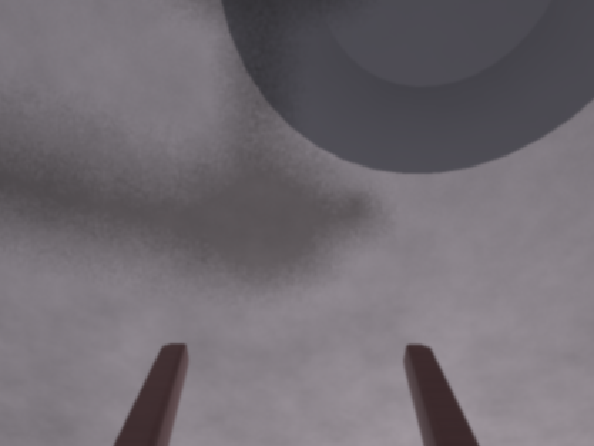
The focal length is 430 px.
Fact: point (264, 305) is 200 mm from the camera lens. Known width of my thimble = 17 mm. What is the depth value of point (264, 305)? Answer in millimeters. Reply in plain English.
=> Measured from the camera, point (264, 305) is 200 mm away.
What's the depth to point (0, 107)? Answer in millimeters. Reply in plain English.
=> The distance between the lens and point (0, 107) is 154 mm.
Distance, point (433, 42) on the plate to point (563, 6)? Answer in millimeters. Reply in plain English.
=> The segment joining point (433, 42) on the plate and point (563, 6) has a length of 38 mm.
